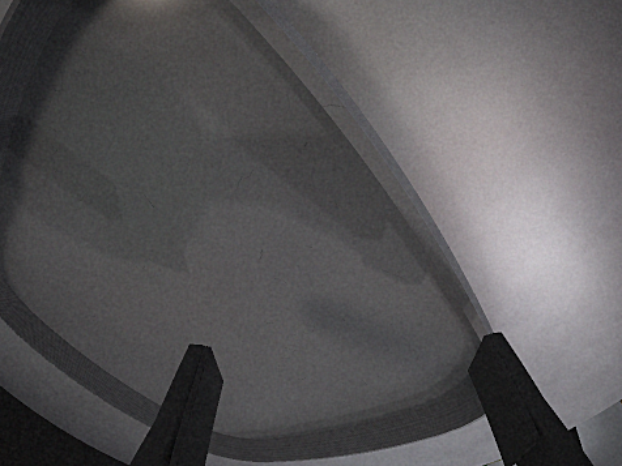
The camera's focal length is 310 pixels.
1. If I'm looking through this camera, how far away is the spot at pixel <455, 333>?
0.137m
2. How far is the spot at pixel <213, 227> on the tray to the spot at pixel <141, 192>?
0.032m
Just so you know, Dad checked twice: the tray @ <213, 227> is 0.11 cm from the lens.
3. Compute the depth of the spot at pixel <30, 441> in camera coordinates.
0.551m
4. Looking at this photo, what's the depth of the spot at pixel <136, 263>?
0.127m
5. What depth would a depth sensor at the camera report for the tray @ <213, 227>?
I think there's been a mix-up: it looks like 0.112m, not 0.11 cm.
